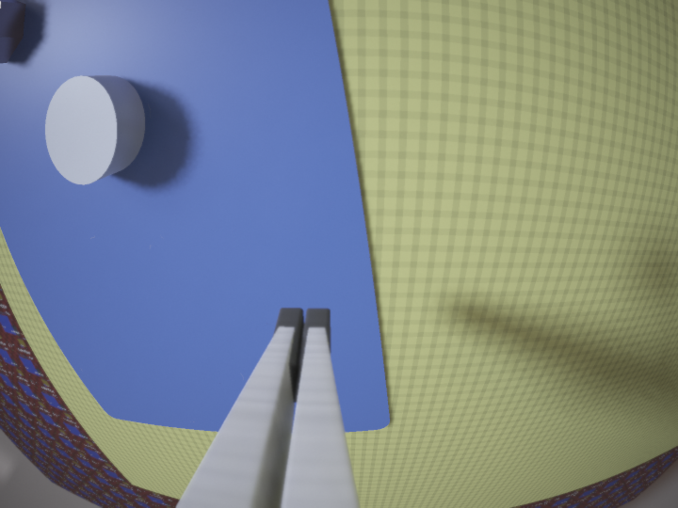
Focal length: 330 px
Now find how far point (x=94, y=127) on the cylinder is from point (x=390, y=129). 12.6 centimetres.
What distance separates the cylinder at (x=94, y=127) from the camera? 10.7 centimetres.
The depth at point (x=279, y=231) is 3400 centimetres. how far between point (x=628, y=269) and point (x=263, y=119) 22.1 centimetres.
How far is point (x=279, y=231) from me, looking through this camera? That 3400 centimetres doesn't fit this picture. I'd estimate 14.8 centimetres.
